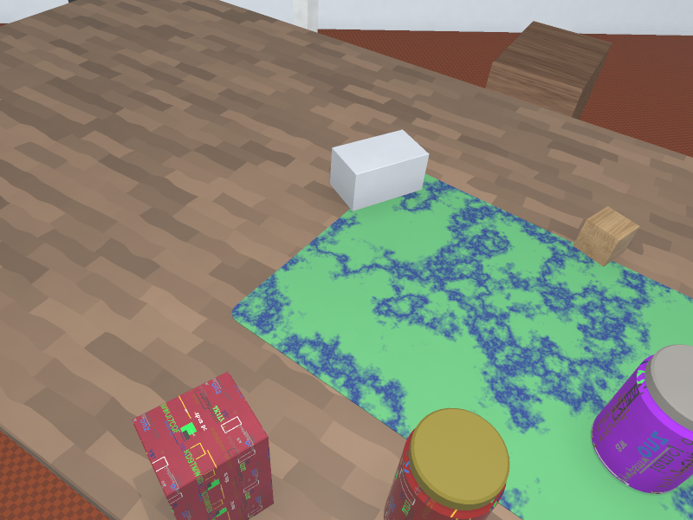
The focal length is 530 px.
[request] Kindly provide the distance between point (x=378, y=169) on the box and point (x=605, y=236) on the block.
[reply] Roughly 31 centimetres
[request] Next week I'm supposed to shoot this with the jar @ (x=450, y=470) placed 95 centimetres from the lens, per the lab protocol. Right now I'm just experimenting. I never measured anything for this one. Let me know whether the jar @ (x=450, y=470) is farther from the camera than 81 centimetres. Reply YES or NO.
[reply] NO
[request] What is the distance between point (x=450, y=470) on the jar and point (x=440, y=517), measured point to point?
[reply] Roughly 3 centimetres
